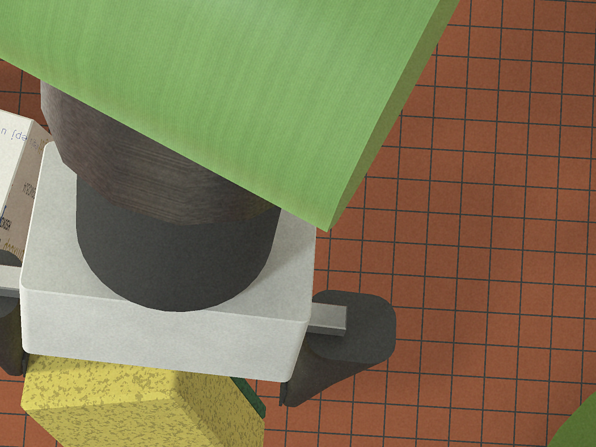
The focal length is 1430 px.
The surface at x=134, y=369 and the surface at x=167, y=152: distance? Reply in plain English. Roughly 18.6 centimeters in a straight line.
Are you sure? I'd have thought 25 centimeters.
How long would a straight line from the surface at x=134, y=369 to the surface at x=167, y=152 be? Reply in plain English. 18.6 centimeters
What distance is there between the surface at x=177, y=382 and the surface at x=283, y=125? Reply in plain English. I'd say 23.1 centimeters.
